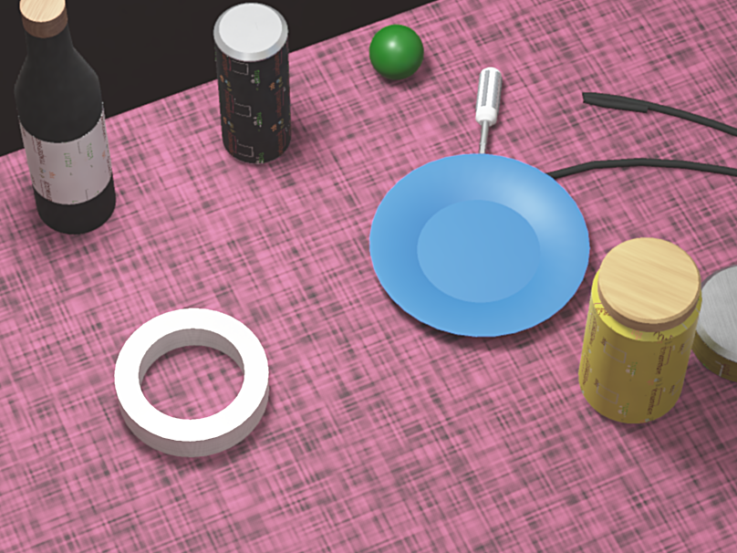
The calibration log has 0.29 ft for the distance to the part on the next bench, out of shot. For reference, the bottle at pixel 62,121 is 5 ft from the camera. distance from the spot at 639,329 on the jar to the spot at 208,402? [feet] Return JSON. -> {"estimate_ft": 1}
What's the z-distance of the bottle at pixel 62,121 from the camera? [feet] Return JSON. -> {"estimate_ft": 5}
